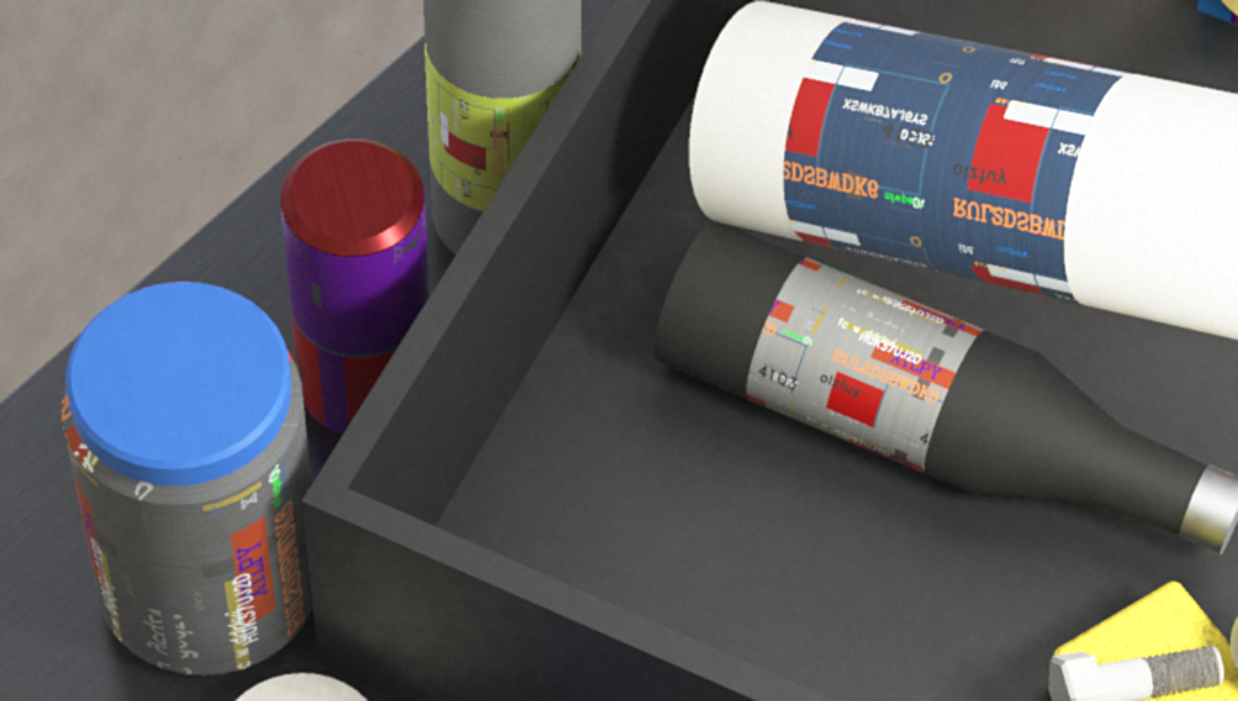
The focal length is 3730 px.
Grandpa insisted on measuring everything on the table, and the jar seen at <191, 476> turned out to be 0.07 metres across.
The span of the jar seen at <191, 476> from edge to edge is 0.07 metres.
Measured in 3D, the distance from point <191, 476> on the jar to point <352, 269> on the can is 0.1 metres.
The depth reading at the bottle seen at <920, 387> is 1.2 metres.
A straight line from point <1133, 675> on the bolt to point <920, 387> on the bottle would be 0.12 metres long.
